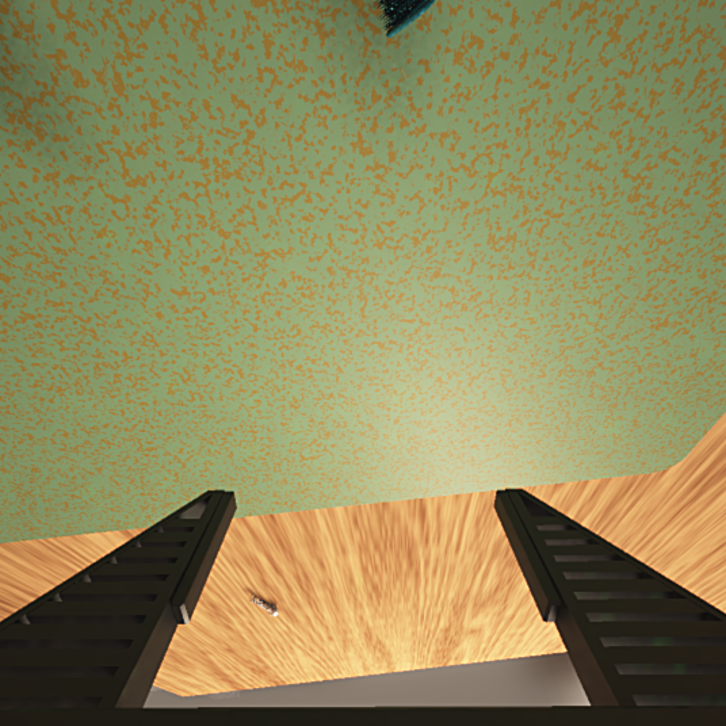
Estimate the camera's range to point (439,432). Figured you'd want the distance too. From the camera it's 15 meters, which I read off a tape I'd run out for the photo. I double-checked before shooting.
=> It looks closer to 0.158 meters, so I'd double-check that 15 meters.
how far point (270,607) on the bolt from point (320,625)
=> 0.08 meters
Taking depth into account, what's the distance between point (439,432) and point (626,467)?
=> 0.109 meters
